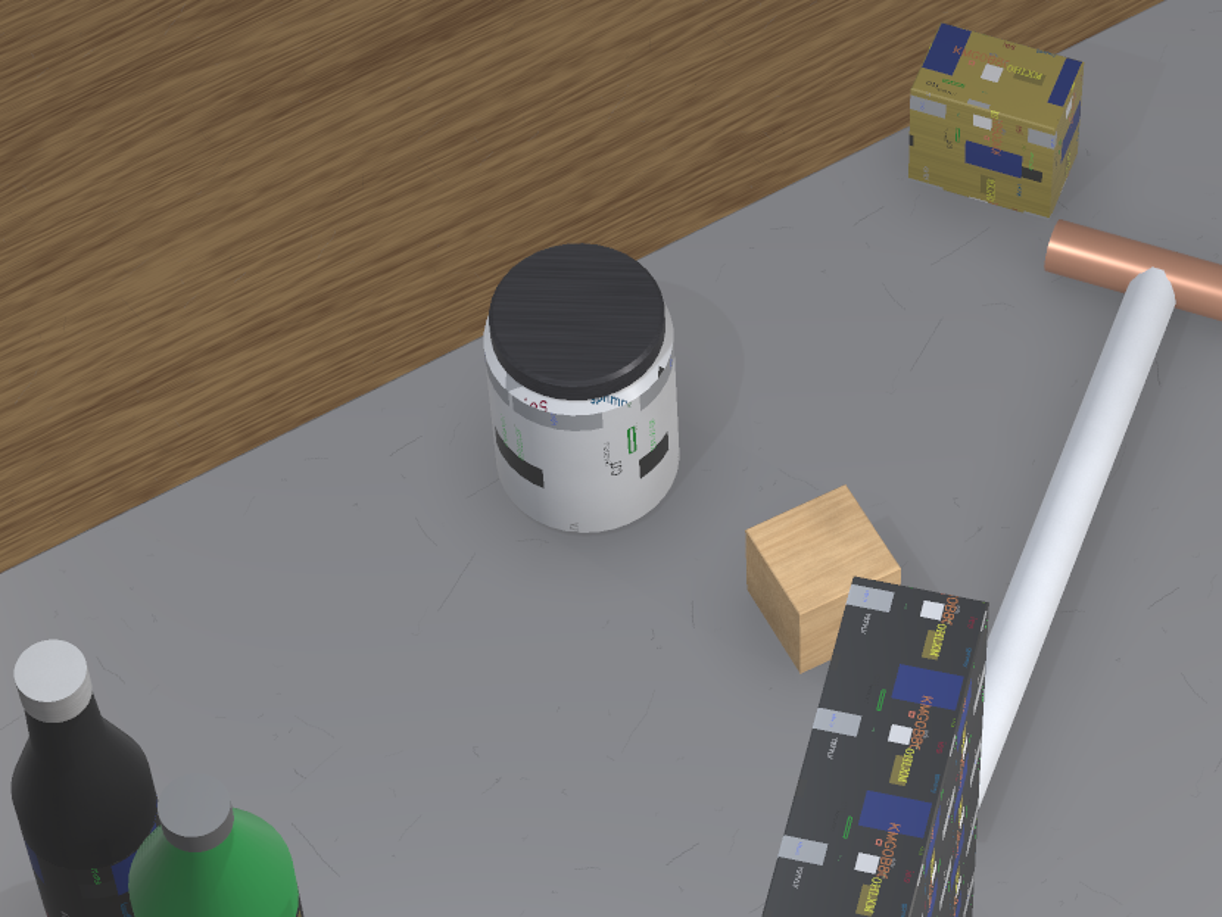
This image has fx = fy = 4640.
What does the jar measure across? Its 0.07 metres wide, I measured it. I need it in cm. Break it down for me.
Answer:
True size ≈ 7.0 cm (given)
Answer: 7.0 cm
